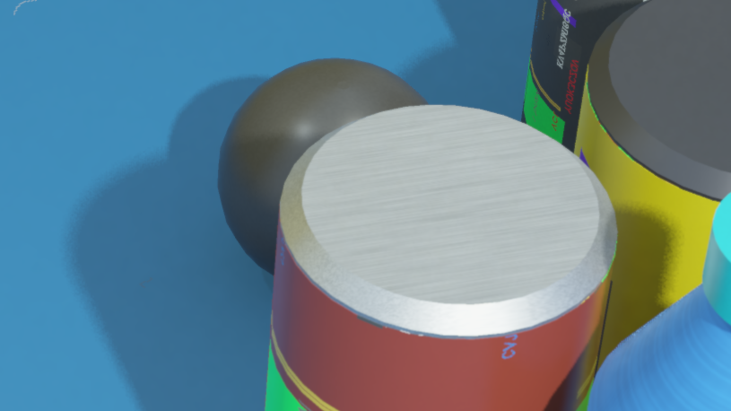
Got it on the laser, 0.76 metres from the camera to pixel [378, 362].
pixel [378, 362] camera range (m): 0.76
